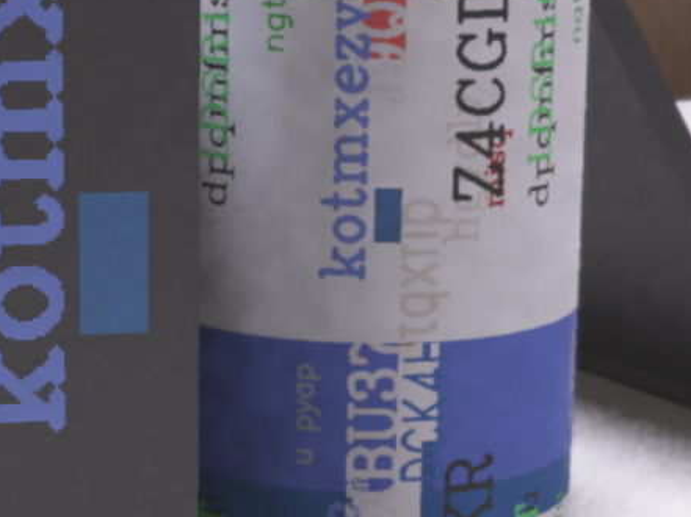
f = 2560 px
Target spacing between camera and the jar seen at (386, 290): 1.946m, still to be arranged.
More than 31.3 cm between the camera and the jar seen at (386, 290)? yes
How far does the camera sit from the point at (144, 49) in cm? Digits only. 27.9
